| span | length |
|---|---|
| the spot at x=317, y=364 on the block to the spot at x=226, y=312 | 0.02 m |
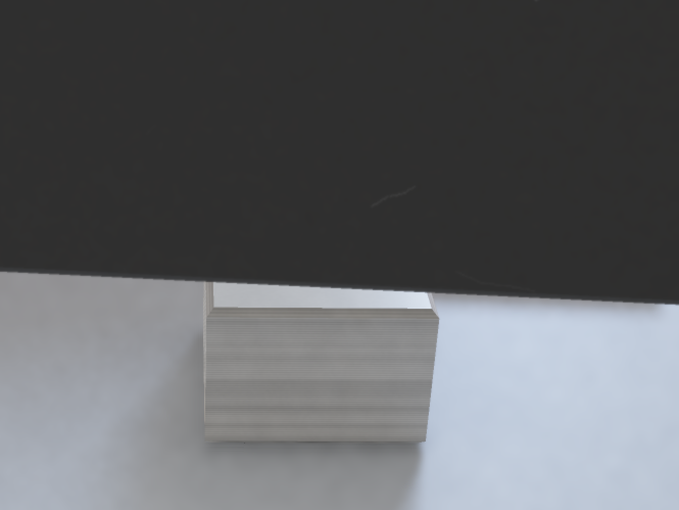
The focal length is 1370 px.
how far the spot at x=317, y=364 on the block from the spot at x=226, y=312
I get 0.02 m.

